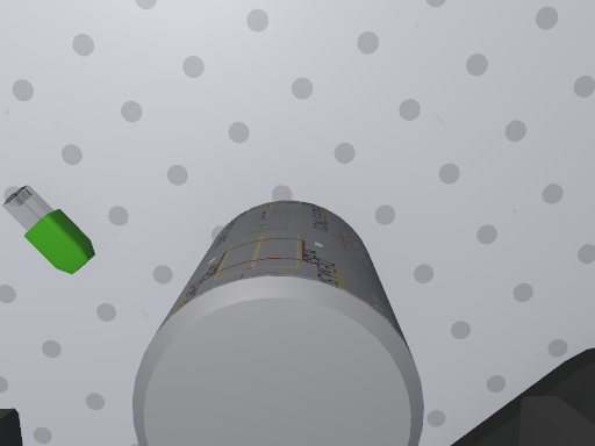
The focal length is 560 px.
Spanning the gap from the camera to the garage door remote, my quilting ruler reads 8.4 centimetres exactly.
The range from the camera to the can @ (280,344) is 13.3 centimetres.
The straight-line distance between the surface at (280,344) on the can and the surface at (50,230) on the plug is 13.6 centimetres.
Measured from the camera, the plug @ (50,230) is 22.6 centimetres away.
